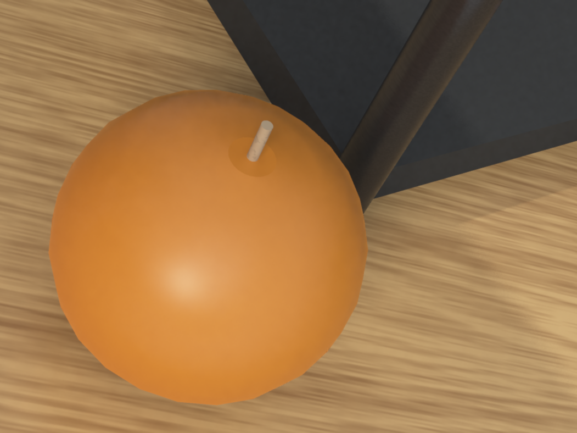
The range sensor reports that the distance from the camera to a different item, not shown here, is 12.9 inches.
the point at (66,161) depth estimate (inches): 10.6
